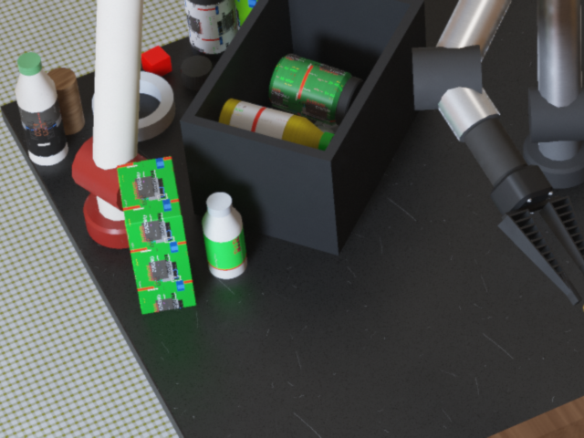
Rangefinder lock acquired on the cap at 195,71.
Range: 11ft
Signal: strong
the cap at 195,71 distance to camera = 11ft
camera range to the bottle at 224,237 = 10ft
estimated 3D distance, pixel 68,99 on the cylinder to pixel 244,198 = 1ft
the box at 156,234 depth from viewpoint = 10ft
